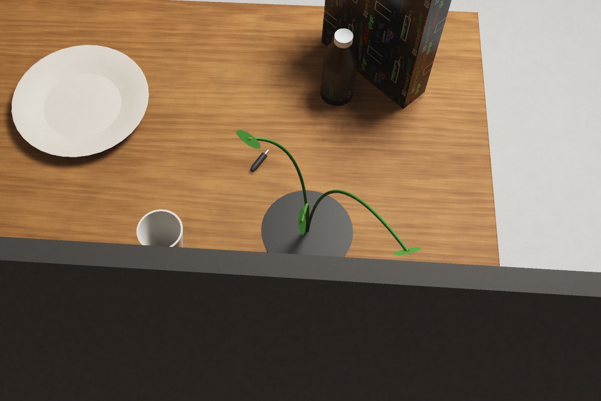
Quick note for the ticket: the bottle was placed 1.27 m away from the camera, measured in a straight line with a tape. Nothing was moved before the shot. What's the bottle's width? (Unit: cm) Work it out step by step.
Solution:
Depth ≈ 127.0 cm (your figure)
Endpoints: (322, 65), (356, 69)
Size in pixels = √((356 − 322)² + (69 − 65)²) = 34 px
Focal length ≈ 770 px
Actual size = depth × size in pixels / focal length = 127.0 × 34 / 770 = 5.6 cm
